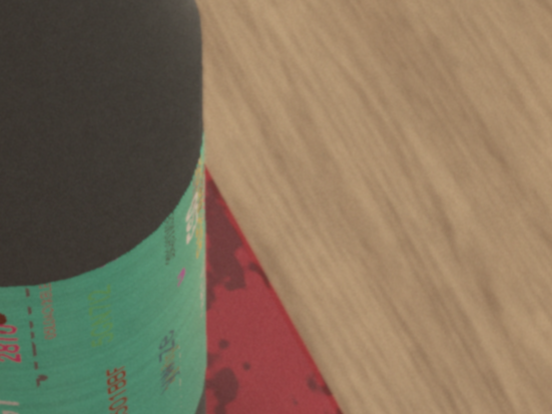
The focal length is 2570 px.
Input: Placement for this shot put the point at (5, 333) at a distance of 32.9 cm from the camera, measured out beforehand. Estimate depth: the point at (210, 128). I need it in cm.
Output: 137.5
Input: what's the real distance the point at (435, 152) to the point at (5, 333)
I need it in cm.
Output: 104.8
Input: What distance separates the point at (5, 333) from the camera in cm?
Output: 32.9
